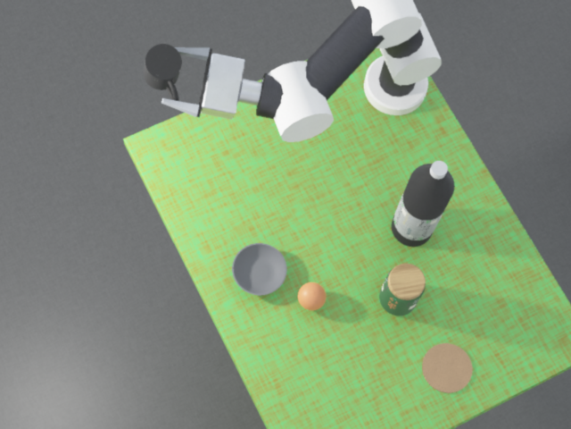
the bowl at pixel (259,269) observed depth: 2.34 metres
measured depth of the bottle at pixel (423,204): 2.16 metres
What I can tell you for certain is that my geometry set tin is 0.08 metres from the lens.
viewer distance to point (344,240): 2.37 metres
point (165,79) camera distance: 2.05 metres
